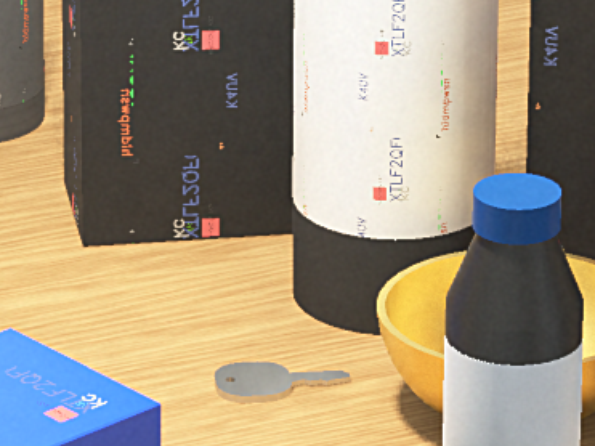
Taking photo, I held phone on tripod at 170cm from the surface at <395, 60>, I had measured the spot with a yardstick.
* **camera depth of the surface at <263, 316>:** 175cm
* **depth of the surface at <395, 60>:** 170cm
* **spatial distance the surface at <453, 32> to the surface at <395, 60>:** 2cm
